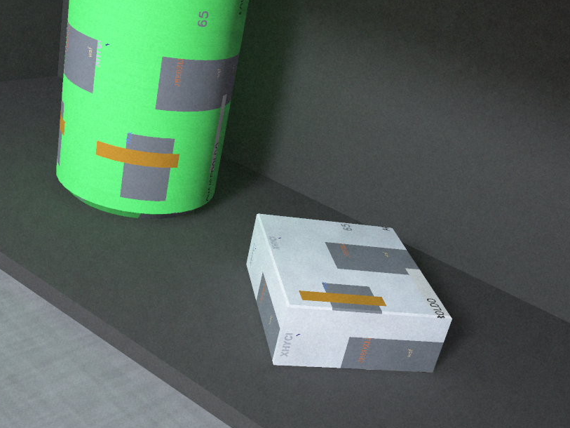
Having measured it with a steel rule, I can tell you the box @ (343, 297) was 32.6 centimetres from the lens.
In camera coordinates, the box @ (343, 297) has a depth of 32.6 centimetres.
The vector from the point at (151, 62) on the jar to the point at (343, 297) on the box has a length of 15.7 centimetres.
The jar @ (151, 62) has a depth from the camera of 38 centimetres.
